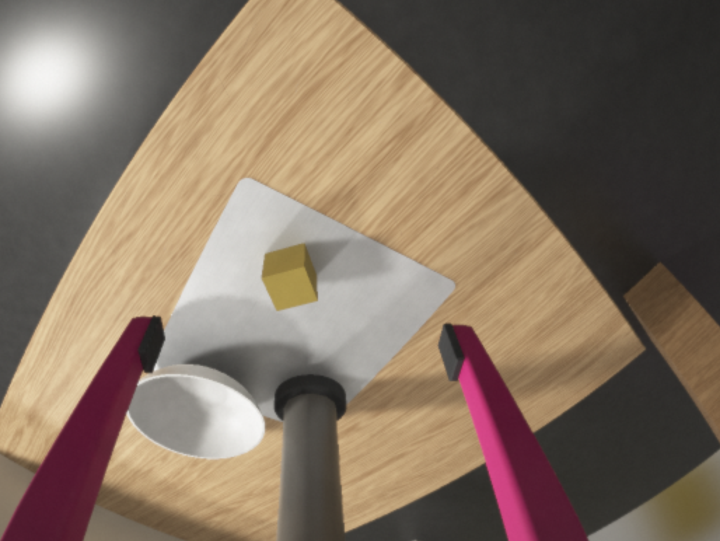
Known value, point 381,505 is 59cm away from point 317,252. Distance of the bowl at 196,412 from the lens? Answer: roughly 57.8cm
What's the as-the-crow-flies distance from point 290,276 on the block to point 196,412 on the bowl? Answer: roughly 29.9cm
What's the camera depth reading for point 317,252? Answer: roughly 45.4cm
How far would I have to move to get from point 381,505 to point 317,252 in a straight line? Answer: 59cm
